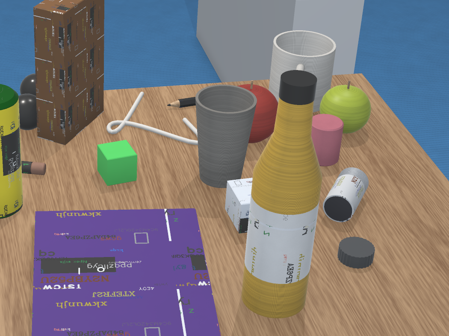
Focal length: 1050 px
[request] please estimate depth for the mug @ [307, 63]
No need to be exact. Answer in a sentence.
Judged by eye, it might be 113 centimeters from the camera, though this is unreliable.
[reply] The mug @ [307, 63] sits 126 centimeters from the camera.
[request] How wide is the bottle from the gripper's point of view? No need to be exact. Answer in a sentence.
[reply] The width of the bottle is 6 centimeters.
